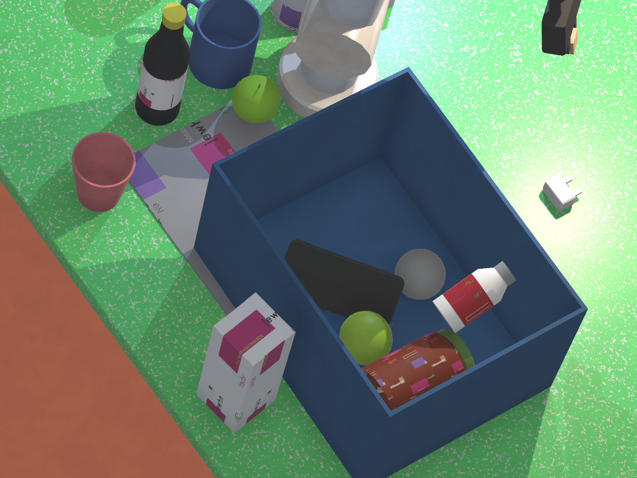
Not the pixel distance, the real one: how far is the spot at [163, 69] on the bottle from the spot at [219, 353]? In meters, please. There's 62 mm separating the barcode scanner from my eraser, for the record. It comes to 0.42 m.
